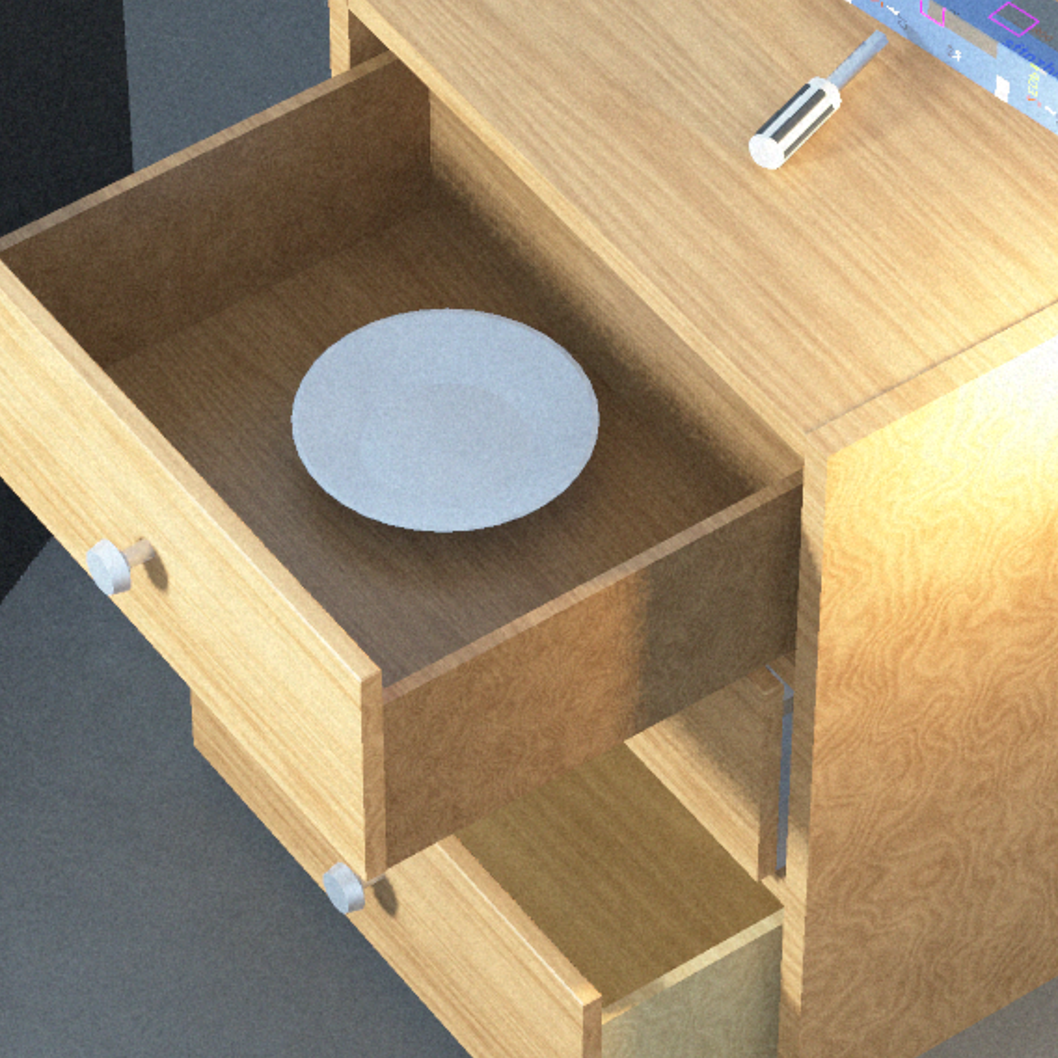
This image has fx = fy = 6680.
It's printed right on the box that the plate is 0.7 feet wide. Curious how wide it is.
Width-wise, the plate comes in at 0.7 feet.

